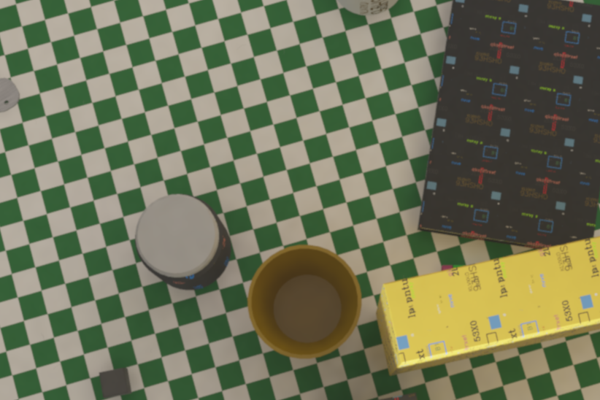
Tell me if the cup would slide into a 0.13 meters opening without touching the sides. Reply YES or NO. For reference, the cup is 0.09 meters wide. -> YES
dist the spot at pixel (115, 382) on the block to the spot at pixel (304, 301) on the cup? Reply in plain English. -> 0.17 meters
